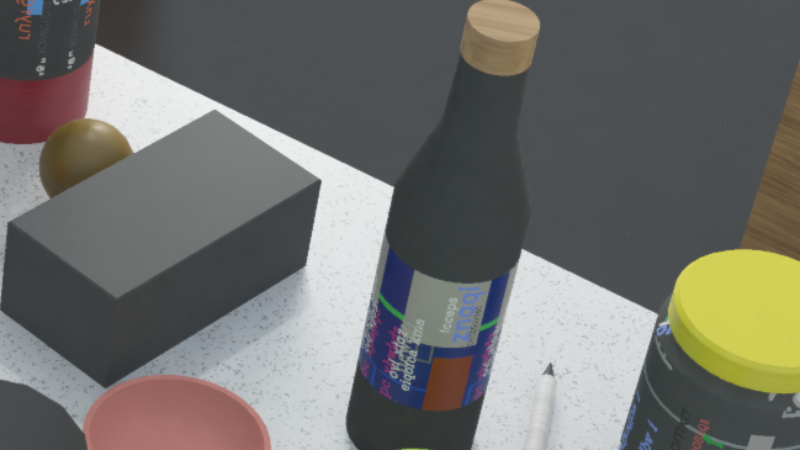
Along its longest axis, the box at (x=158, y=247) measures 0.154 m.
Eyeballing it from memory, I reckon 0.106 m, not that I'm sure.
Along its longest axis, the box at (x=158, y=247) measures 0.154 m.
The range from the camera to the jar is 1.196 m.
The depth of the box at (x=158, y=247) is 1.301 m.
